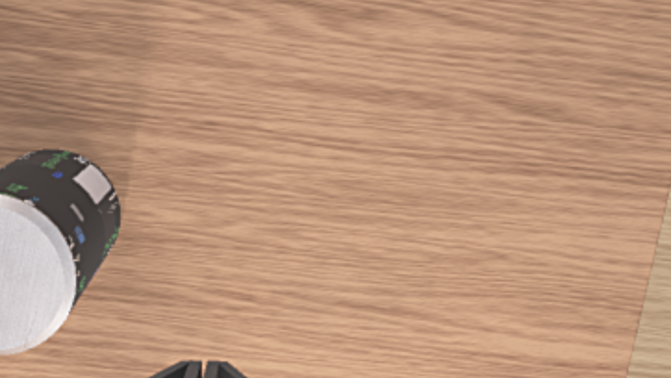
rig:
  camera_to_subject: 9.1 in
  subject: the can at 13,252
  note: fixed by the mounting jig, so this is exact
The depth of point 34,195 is 9.4 in.
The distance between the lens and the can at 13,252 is 9.1 in.
